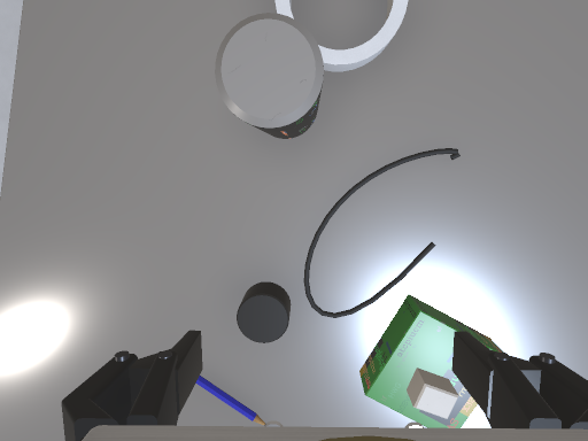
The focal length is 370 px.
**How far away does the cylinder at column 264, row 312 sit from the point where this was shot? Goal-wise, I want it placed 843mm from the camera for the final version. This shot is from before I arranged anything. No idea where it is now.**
The cylinder at column 264, row 312 sits about 308mm away.

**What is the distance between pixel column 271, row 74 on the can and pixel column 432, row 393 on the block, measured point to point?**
roughly 253mm

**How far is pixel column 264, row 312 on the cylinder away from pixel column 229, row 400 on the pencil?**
Around 108mm.

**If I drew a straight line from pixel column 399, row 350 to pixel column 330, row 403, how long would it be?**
Around 99mm.

